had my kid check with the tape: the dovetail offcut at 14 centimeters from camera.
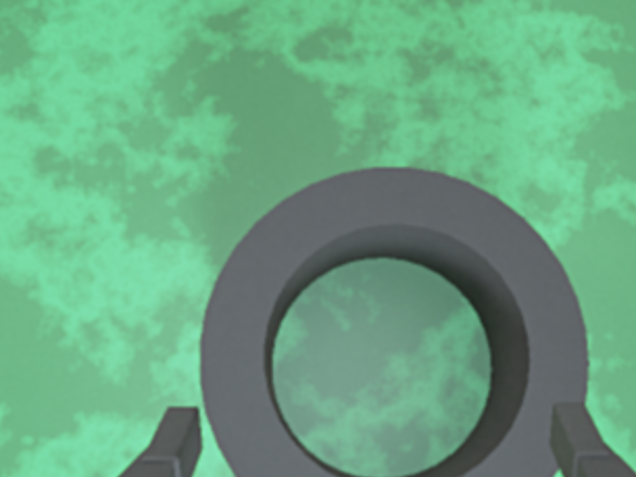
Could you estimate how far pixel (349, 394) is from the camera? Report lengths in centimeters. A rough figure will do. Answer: 25 centimeters
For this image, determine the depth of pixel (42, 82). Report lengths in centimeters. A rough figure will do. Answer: 28 centimeters
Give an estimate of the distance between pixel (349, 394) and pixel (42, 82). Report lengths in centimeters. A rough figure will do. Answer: 15 centimeters
